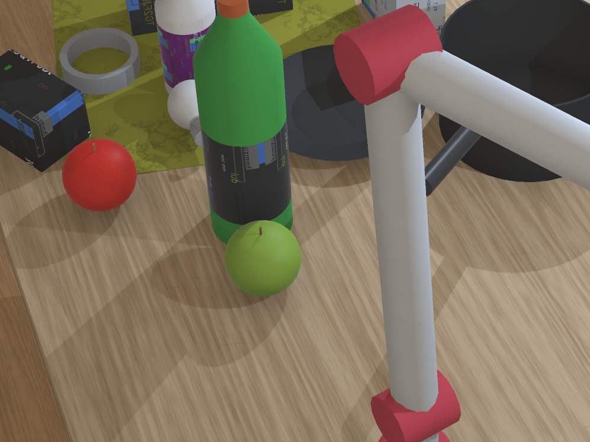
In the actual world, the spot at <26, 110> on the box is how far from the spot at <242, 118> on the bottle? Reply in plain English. Going straight from the spot at <26, 110> on the box to the spot at <242, 118> on the bottle covers 0.32m.
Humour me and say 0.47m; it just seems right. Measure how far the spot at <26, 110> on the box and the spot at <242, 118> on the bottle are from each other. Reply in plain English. As the crow flies, the spot at <26, 110> on the box to the spot at <242, 118> on the bottle is 0.32m.
